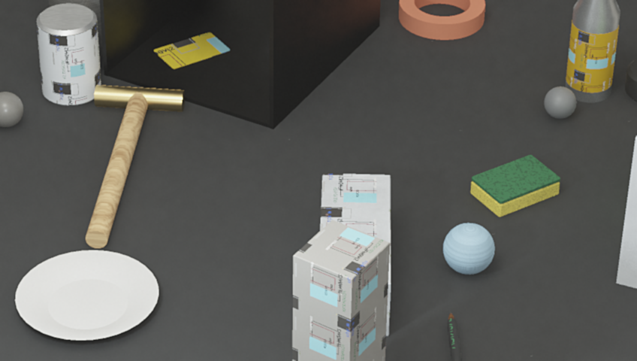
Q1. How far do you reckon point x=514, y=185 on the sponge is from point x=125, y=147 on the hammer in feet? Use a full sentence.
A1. The vector from point x=514, y=185 on the sponge to point x=125, y=147 on the hammer has a length of 1.5 ft.

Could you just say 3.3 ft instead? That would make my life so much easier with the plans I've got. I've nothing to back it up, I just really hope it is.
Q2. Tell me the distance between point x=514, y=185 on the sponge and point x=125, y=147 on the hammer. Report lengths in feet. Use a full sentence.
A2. The distance from point x=514, y=185 on the sponge to point x=125, y=147 on the hammer is 1.5 ft.

